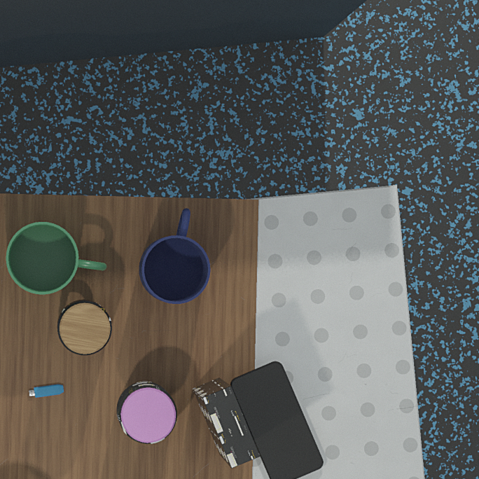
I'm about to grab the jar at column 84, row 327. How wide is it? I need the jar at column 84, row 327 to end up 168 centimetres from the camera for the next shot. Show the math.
Distance from the camera ≈ 252.5 cm
Edge pixels: (57, 327), (111, 327)
Size in the image = 111 - 57 = 54 px
Focal length ≈ 2050 px
Actual size = distance from the camera * size in the image / focal length = 252.5 * 54 / 2050 = 6.7 cm
